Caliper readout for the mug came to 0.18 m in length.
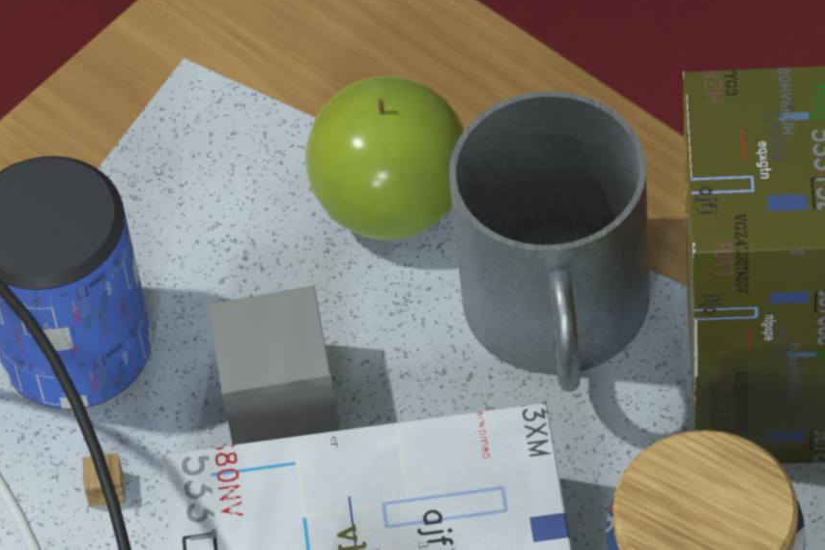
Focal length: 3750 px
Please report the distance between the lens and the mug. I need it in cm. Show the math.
True size = 18.0 cm (from the question)
Edges: (545, 92), (554, 373)
Apparent size = sqrt((554 - 545)**2 + (373 - 92)**2) = 281 px
Distance = focal length * true size / apparent size = 3750 * 18.0 / 281 = 240.2 cm
